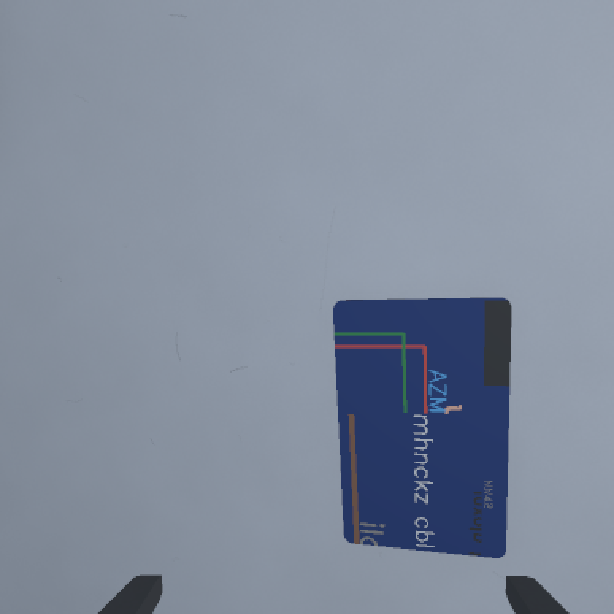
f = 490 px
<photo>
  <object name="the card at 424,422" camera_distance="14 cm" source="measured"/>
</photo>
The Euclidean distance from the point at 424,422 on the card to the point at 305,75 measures 10 cm.
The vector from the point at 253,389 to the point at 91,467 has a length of 7 cm.
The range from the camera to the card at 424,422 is 14 cm.
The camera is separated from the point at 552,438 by 13 cm.
